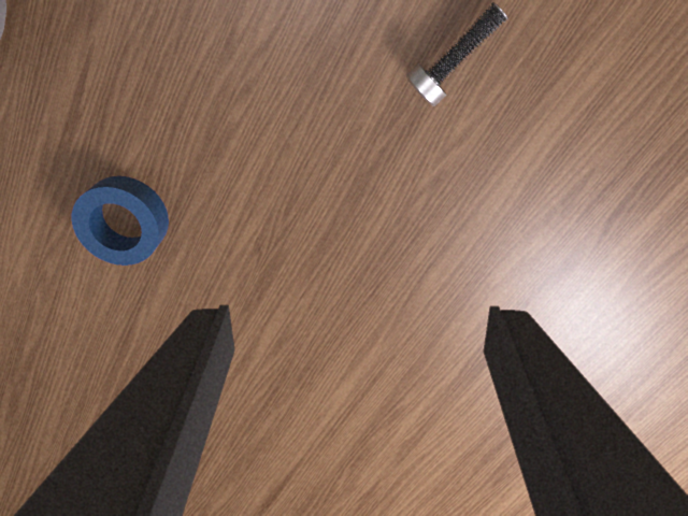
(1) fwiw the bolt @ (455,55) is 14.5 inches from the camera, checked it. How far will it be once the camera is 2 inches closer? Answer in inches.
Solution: 12.5 inches
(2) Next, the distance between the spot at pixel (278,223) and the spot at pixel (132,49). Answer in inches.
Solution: 6.7 inches
